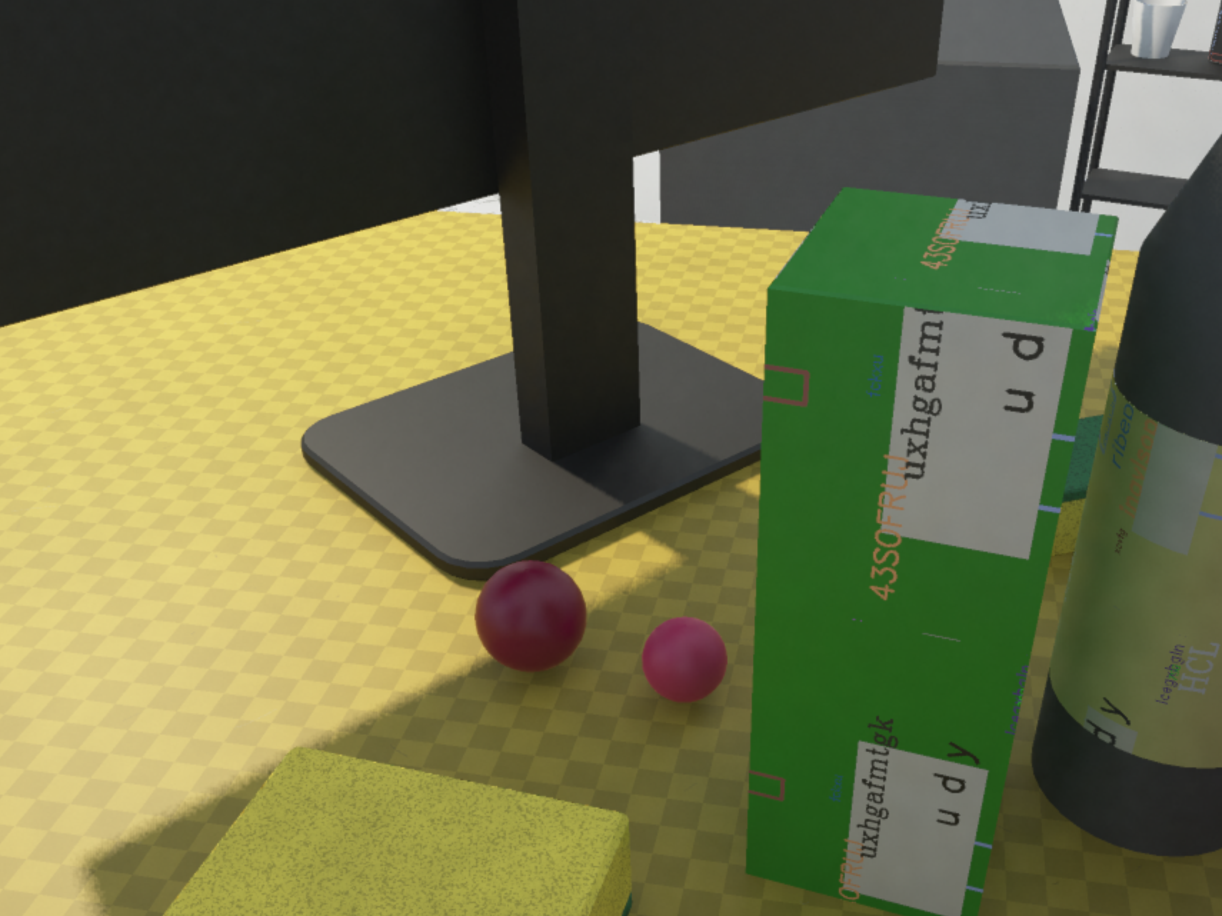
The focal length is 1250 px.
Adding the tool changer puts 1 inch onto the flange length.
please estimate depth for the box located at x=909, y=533 around 12.2 inches
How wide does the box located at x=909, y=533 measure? around 2.9 inches
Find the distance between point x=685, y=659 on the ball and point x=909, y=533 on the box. around 6.2 inches
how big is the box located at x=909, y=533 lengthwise around 8.3 inches
